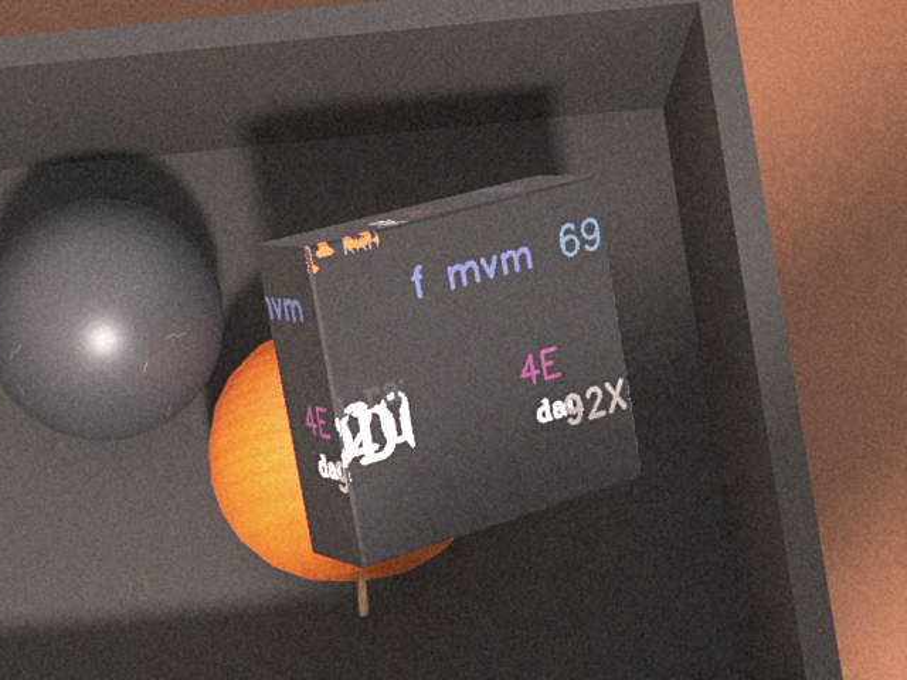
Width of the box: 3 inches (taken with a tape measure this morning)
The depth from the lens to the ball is 19 inches.
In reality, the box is 3 inches wide.
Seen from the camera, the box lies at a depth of 18 inches.
